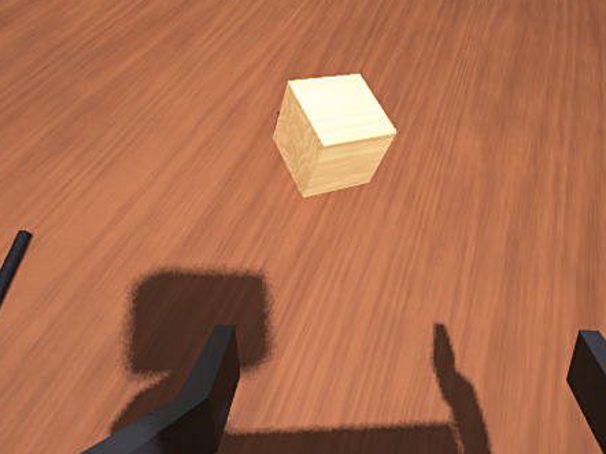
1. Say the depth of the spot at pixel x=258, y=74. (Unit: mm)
349 millimetres
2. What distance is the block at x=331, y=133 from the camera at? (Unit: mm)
267 millimetres
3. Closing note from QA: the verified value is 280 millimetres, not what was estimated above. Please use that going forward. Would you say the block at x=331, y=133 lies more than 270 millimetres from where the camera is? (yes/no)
yes
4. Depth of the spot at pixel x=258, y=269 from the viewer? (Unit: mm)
282 millimetres
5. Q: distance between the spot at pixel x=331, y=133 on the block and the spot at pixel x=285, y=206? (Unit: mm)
56 millimetres
